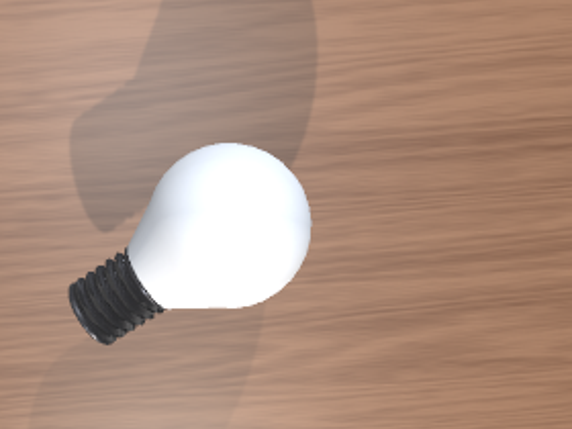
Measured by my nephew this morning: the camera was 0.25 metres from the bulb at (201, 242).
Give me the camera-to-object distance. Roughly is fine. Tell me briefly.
That's given as 0.25 metres.
